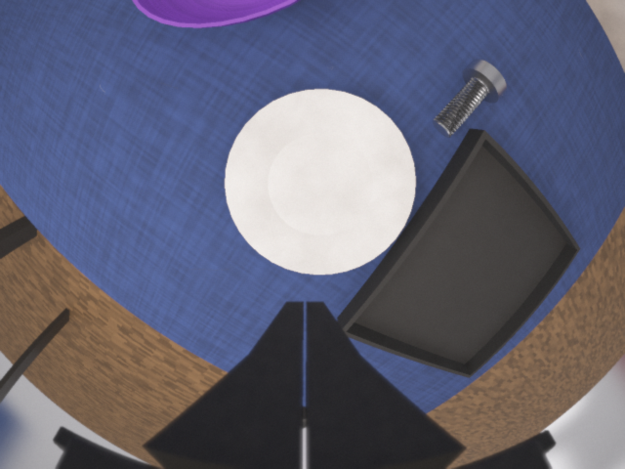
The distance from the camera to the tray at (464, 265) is 25 centimetres.
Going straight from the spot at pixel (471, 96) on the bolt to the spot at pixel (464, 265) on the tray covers 17 centimetres.
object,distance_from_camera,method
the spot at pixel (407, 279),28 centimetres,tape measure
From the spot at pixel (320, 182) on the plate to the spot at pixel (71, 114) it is 31 centimetres.
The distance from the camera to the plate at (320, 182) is 24 centimetres.
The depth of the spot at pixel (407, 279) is 28 centimetres.
